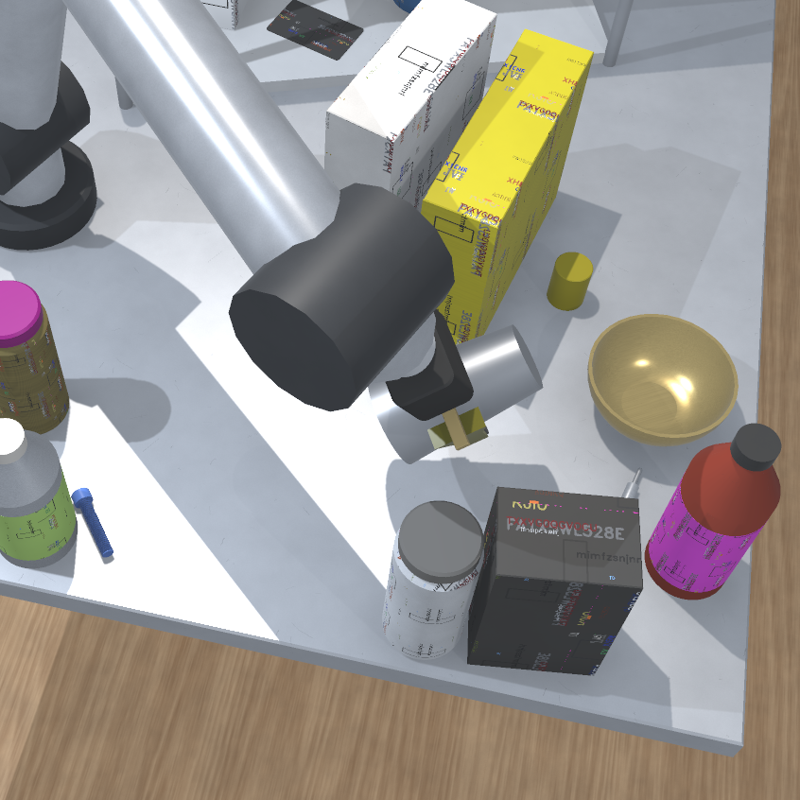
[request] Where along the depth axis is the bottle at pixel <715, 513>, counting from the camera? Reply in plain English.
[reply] Maybe 890 millimeters.
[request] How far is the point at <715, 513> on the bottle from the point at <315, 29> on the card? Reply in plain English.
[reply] Approximately 679 millimeters.
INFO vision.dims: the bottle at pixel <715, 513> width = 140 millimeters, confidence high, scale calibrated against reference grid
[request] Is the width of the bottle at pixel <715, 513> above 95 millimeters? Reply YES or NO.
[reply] YES
